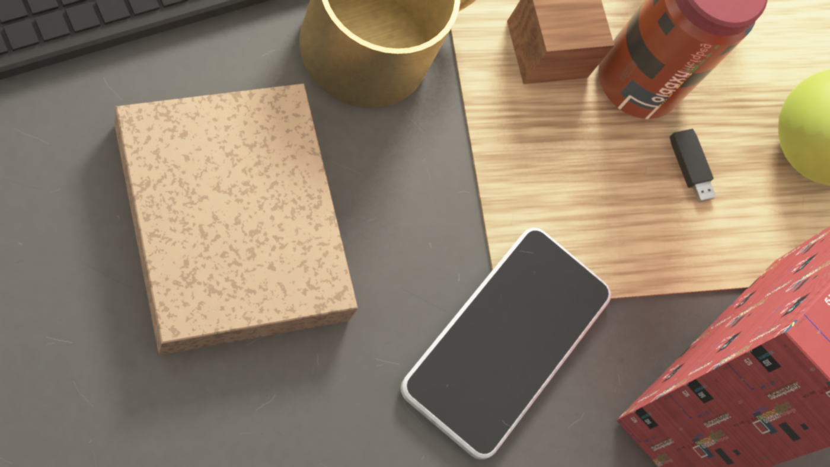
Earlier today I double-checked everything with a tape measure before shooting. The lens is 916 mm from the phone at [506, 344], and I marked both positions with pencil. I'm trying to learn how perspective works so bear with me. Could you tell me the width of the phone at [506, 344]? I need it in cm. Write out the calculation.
Distance: about 91.6 cm (from the question)
Edges: (463, 307), (550, 378)
Span in the image = sqrt((550 - 463)^2 + (378 - 307)^2) = 112 px
Focal length: about 1280 px
Real span = distance * span in the image / focal length = 91.6 * 112 / 1280 = 8.0 cm
